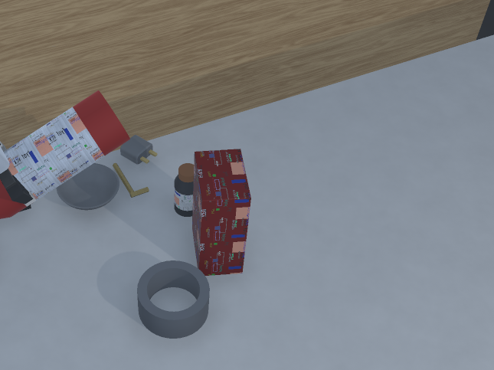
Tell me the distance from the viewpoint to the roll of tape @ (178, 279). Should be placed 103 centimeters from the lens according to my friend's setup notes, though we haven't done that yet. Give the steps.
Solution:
True size: about 10.0 cm
Edges: (138, 299), (208, 299)
Size in the image = 208 - 138 = 70 px
Focal length: about 750 px
Distance = focal length * true size / size in the image = 750 * 10.0 / 70 = 107.1 cm
